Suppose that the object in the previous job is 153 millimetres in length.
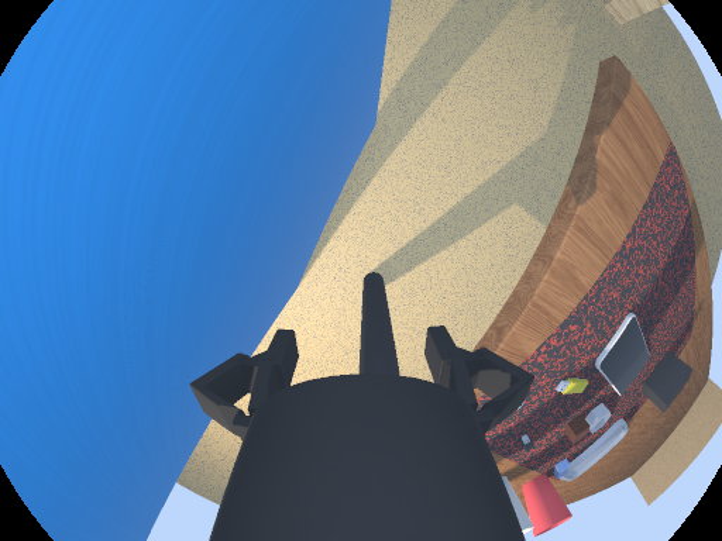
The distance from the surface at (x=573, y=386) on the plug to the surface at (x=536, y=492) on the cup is 262 millimetres.
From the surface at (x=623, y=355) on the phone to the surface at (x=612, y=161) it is 222 millimetres.
